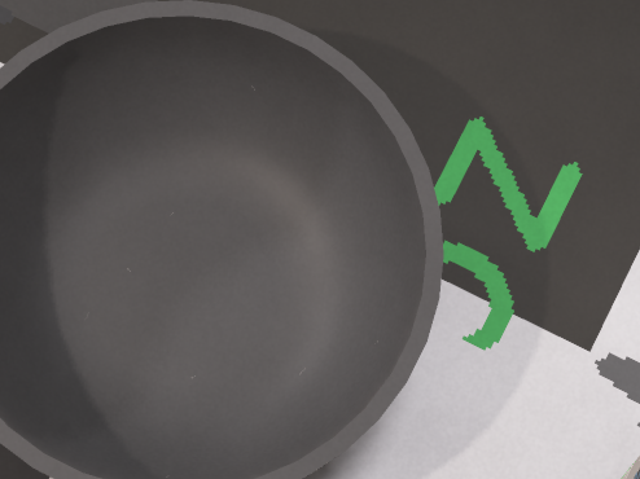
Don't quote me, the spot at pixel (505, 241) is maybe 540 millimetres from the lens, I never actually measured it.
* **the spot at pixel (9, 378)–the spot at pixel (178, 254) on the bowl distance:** 40 millimetres.
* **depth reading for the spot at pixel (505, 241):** 449 millimetres.
